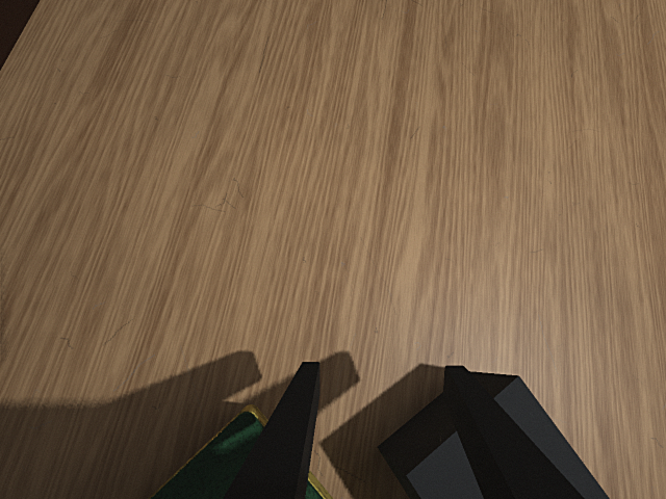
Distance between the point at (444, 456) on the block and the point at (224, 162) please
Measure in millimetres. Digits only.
145
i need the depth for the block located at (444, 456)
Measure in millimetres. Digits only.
110
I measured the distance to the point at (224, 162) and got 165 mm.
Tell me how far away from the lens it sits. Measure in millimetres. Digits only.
165
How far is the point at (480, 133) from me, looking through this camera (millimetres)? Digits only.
190
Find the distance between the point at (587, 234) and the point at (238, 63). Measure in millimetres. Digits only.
198
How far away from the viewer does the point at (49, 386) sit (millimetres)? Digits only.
131
